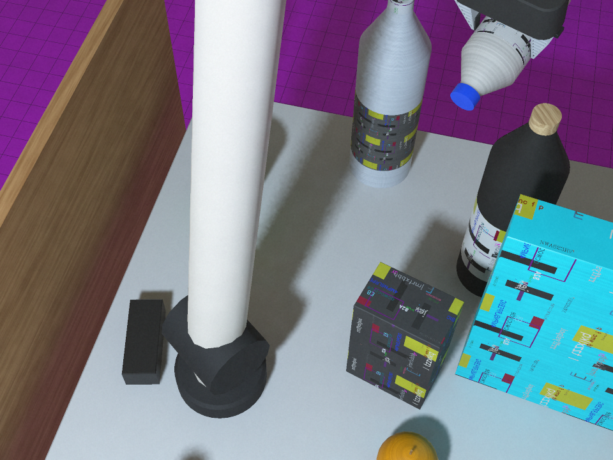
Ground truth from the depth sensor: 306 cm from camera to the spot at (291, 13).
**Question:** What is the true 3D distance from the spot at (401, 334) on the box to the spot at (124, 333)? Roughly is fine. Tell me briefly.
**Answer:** Straight line: 45 cm.

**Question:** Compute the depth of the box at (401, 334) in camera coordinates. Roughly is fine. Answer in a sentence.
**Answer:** That's 108 cm.

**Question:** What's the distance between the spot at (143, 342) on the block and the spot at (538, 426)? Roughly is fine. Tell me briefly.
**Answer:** Straight line: 58 cm.

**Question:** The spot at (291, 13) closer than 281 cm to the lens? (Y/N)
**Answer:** N

